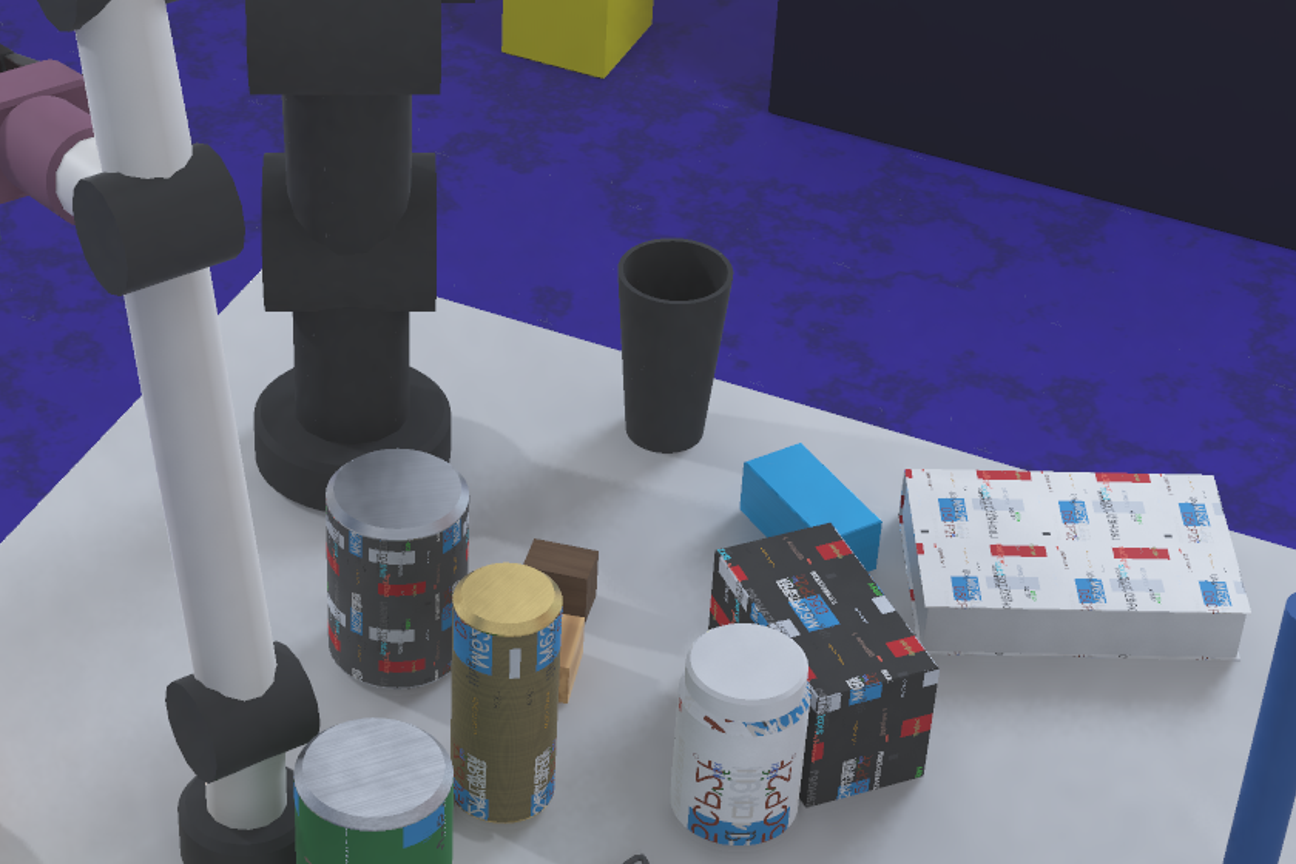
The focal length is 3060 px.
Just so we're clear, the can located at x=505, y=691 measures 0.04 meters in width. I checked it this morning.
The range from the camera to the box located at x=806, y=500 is 1.3 meters.
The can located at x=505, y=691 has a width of 0.04 meters.
